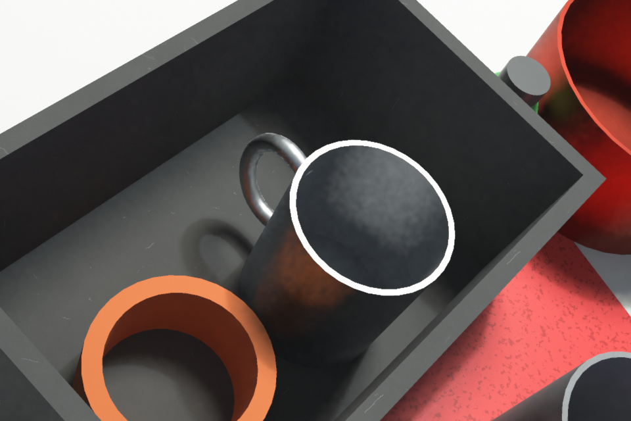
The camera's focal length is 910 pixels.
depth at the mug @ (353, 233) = 54.5 centimetres
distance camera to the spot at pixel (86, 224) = 51.4 centimetres
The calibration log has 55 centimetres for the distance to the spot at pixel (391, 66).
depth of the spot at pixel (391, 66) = 55 centimetres
